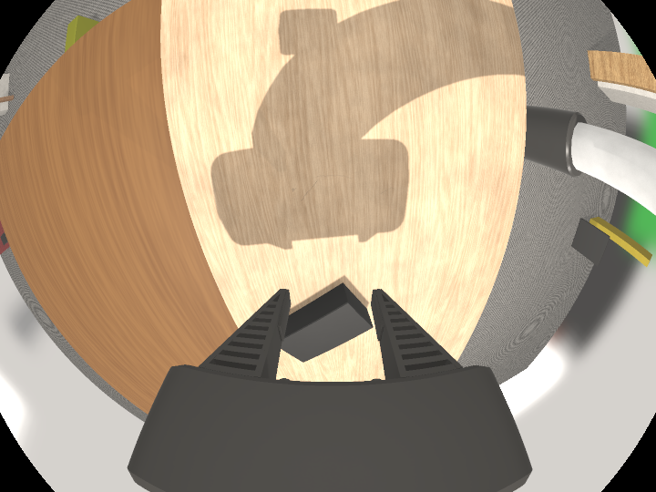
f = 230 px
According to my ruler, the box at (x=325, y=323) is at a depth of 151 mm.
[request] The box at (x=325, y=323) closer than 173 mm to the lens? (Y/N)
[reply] Y
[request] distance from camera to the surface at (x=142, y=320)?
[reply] 163 mm
